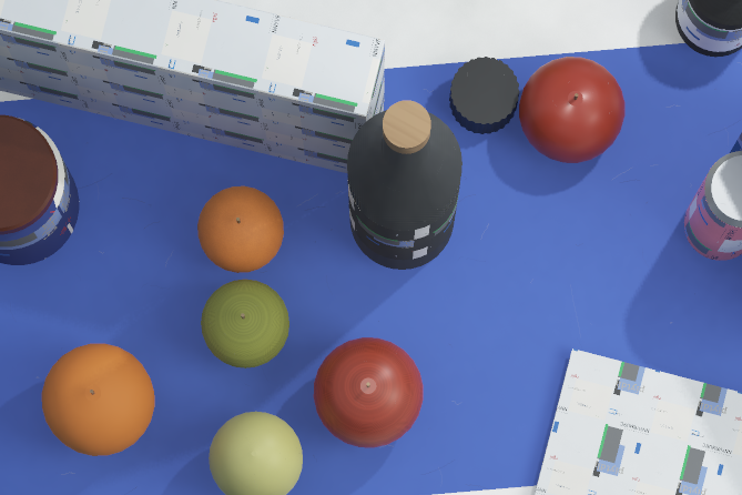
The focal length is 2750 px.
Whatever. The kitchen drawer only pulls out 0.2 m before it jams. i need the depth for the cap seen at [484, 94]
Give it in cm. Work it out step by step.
True span ≈ 4.9 cm
Opposite edges: (450, 89), (517, 100)
Span in pixels = √((517 − 450)² + (100 − 89)²) = 68 px
Depth = focal length × true span ÷ span in pixels = 2750 × 4.9 ÷ 68 = 198.2 cm
